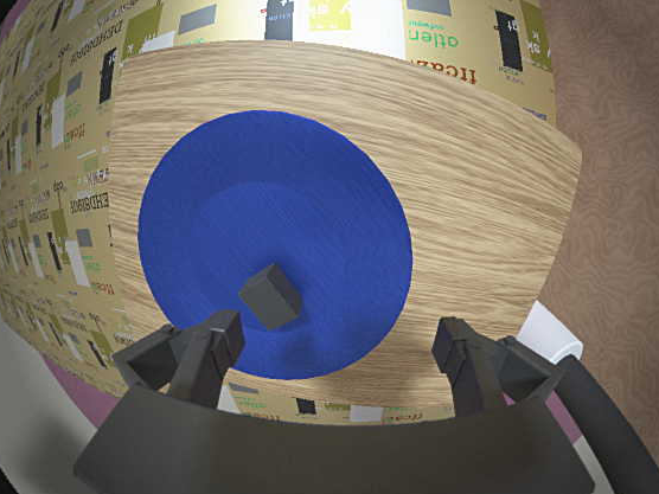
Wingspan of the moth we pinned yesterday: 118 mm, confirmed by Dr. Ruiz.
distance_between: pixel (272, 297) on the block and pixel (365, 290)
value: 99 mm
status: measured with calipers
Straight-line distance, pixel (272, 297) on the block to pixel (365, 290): 99 mm.
